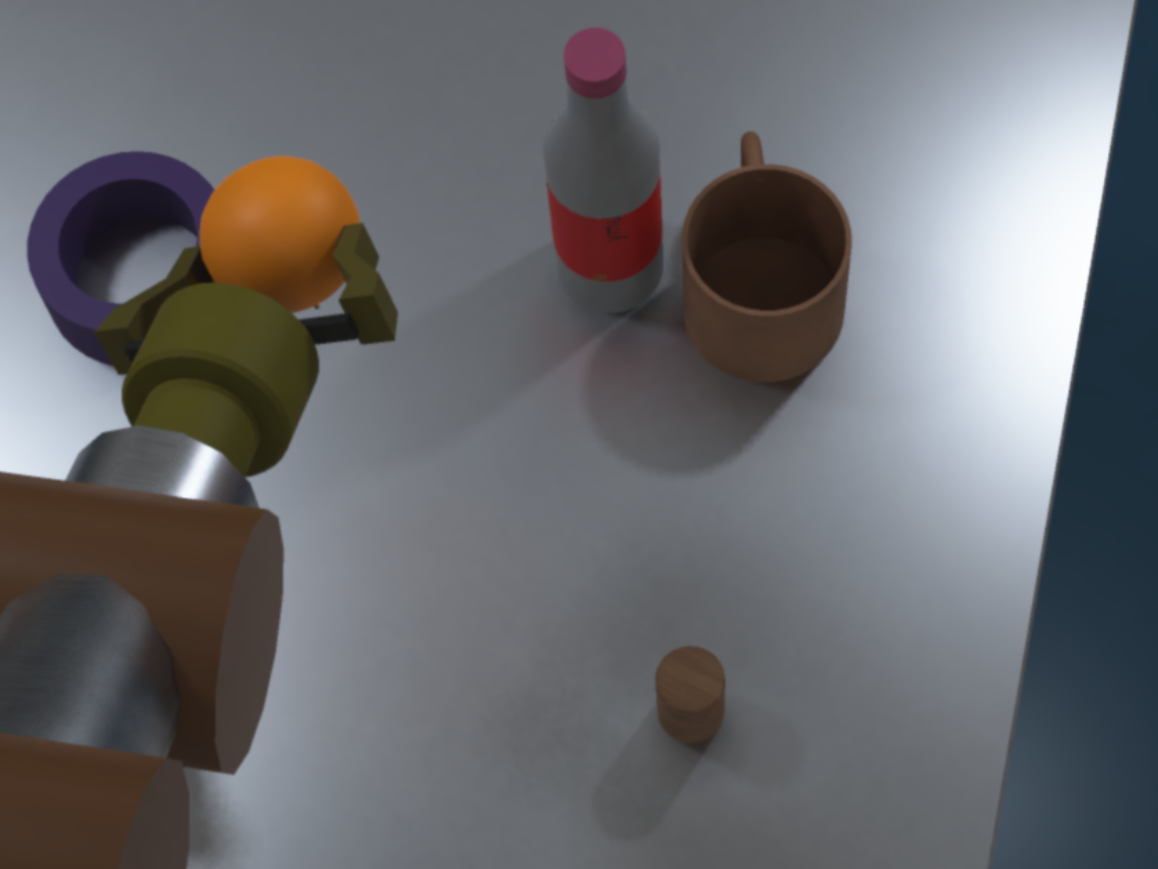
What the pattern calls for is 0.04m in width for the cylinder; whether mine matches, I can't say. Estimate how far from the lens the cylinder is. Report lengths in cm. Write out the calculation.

Real size ~ 3.4 cm
Opposite edges: (657, 694), (724, 694)
Size in pixels = 724 - 657 = 67 px
Focal length ~ 2800 px
Depth = focal length * real size / size in pixels = 2800 * 3.4 / 67 = 142.1 cm
